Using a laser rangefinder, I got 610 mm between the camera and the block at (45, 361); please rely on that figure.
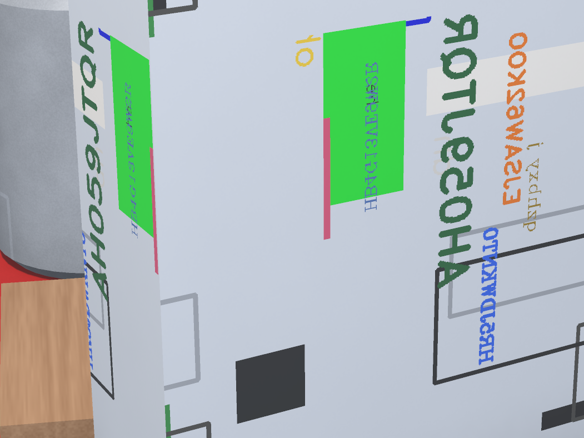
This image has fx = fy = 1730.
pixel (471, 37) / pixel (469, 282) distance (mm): 80
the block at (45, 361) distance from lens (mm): 610
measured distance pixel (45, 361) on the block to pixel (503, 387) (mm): 162
